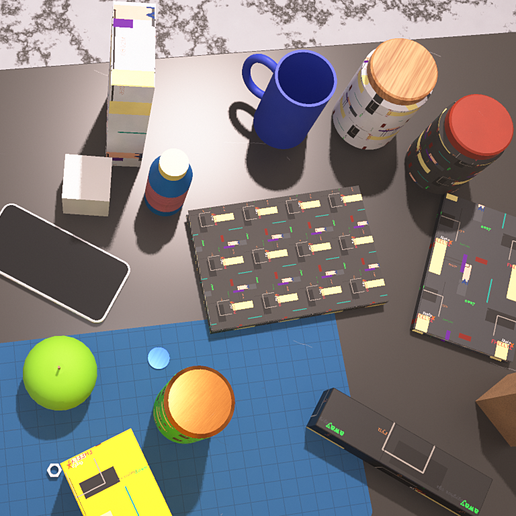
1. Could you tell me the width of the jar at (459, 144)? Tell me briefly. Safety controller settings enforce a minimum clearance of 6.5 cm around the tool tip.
Something like 7.5 cm.
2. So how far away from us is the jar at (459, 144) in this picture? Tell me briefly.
Around 82.1 cm.
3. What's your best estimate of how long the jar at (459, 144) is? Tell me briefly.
Around 12.8 cm long.
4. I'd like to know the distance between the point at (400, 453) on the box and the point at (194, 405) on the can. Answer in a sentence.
It's about 24.3 cm.
